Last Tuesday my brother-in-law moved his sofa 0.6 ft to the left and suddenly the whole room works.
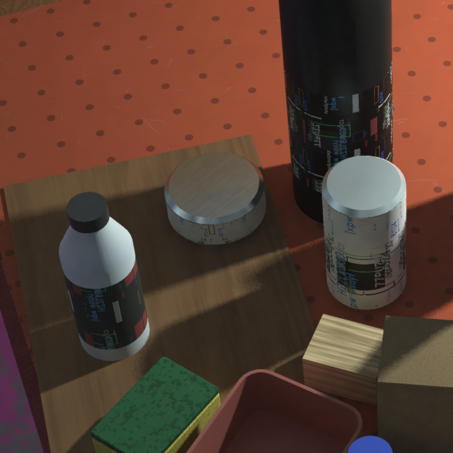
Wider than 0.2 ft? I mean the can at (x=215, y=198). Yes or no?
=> Yes
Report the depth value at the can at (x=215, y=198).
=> Roughly 4.4 ft
